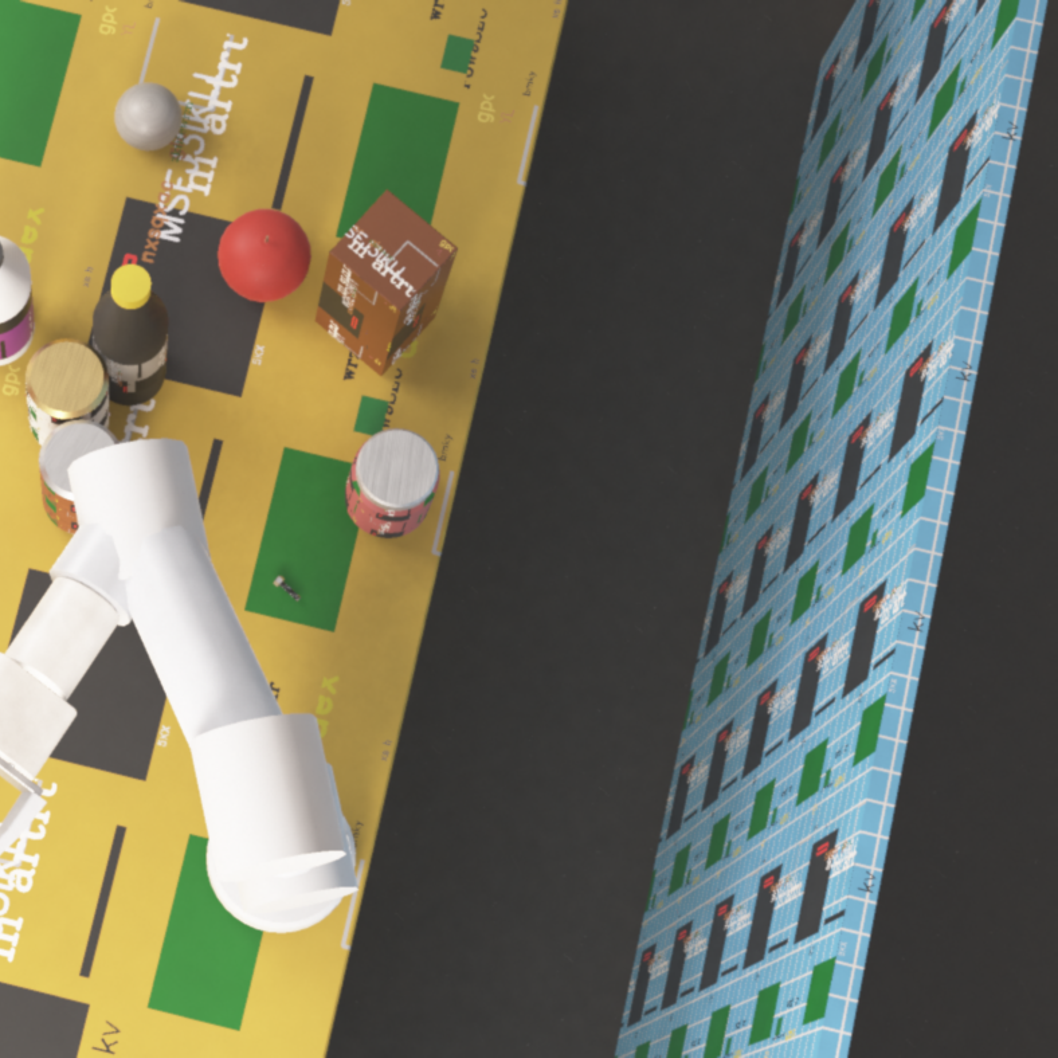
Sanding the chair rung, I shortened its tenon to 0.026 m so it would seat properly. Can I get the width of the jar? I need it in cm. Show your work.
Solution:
Distance from the camera ≈ 242.2 cm
Edge pixels: (350, 469), (433, 496)
Span in pixels = √((433 - 350)² + (496 - 469)²) = 87 px
Focal length ≈ 3060 px
Actual span = distance from the camera × span in pixels / focal length = 242.2 × 87 / 3060 = 6.9 cm
